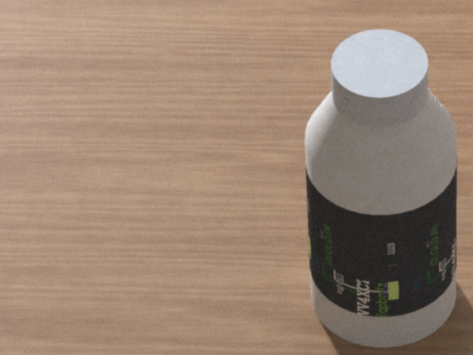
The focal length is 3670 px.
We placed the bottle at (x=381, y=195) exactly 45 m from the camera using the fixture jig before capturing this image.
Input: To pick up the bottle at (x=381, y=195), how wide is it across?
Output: 1.9 inches
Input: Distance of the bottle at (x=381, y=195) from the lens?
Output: About 45 inches, going by the photo. Is 45 m a typo?
